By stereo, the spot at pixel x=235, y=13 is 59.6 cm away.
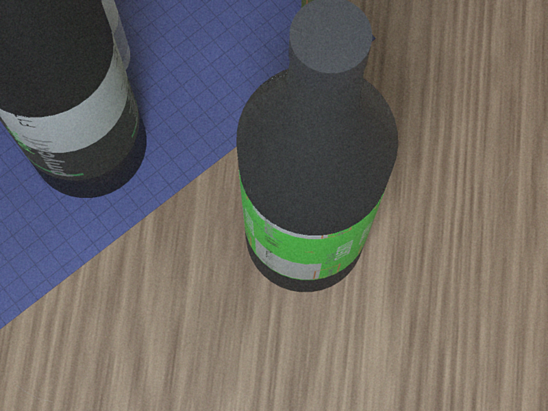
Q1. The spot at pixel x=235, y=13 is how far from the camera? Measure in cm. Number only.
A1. 59.6

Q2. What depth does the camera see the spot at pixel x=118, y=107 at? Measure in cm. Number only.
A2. 48.7

